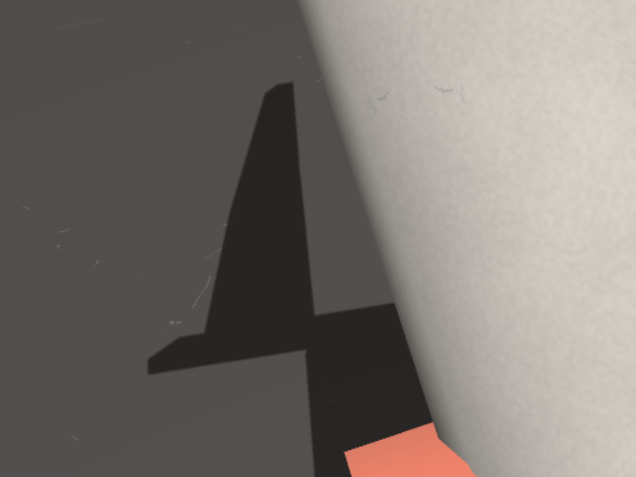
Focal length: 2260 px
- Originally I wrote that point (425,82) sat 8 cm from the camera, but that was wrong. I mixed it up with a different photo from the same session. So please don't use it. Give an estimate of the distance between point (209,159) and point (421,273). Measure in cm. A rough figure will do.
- approximately 44 cm
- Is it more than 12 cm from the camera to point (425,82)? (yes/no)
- yes
